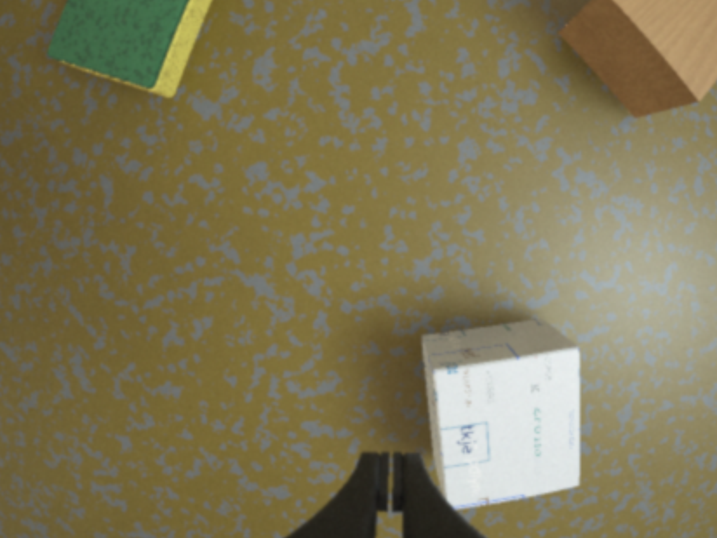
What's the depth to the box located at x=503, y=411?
18.5 cm
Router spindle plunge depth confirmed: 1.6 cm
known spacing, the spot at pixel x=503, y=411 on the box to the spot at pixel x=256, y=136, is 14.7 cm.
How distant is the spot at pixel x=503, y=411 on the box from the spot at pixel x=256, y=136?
14.7 cm
